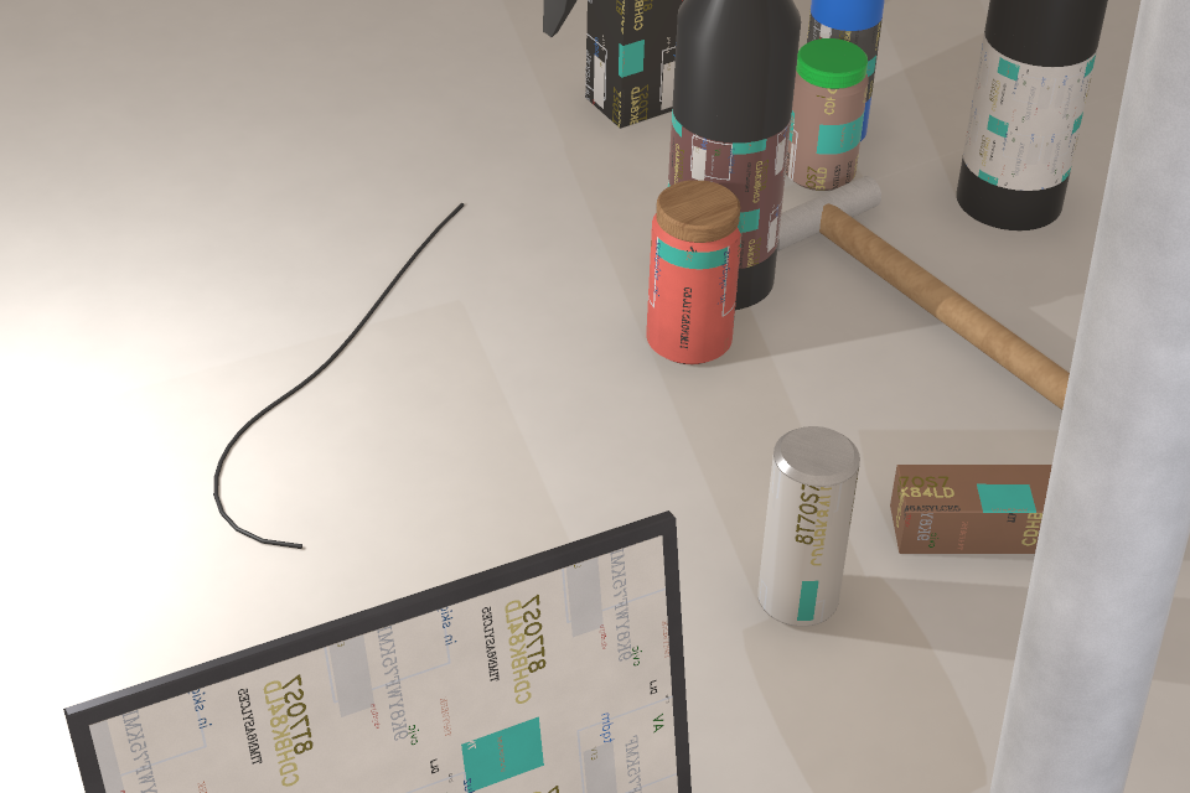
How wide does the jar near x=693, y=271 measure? around 0.06 m
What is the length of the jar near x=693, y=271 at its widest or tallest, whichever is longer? around 0.14 m
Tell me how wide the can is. around 0.05 m
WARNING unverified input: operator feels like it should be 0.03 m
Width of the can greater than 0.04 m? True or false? true
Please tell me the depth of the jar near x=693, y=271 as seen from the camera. around 1.41 m
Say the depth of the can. around 1.21 m
